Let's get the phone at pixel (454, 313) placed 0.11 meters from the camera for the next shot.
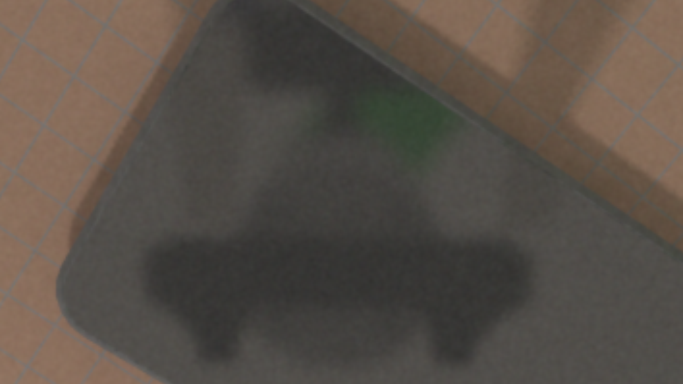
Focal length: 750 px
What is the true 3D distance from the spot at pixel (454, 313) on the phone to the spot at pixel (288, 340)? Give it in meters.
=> 0.03
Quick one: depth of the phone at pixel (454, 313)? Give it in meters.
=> 0.131
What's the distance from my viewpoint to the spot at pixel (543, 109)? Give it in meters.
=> 0.133
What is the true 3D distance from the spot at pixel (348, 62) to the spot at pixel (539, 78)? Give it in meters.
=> 0.034
